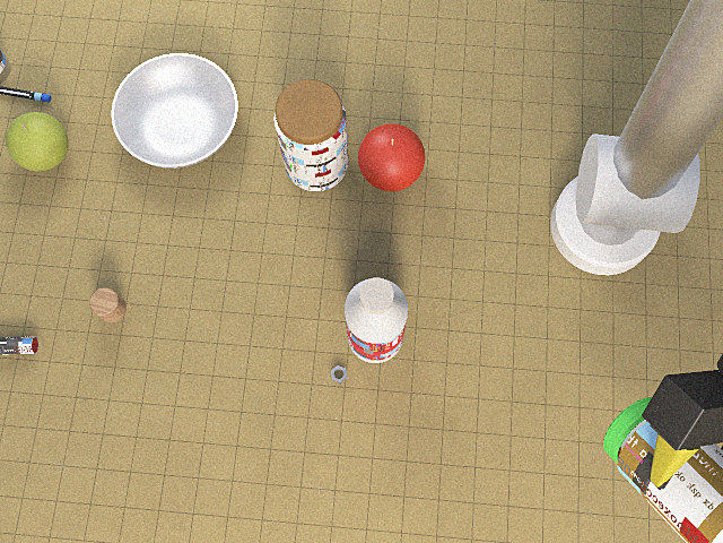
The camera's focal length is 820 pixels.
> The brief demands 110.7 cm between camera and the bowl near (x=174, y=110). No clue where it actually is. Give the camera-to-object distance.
95 cm
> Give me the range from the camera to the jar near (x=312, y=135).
79.9 cm
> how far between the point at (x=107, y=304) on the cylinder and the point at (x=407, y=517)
37.6 cm
